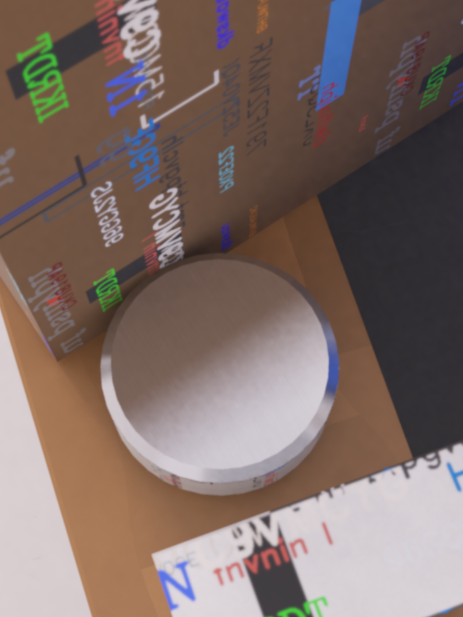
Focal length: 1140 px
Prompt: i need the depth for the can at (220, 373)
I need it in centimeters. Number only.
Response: 40

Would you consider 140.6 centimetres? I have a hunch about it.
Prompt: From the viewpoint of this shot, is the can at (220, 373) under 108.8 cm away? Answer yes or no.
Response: yes

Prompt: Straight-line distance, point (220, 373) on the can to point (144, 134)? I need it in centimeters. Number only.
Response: 10.9

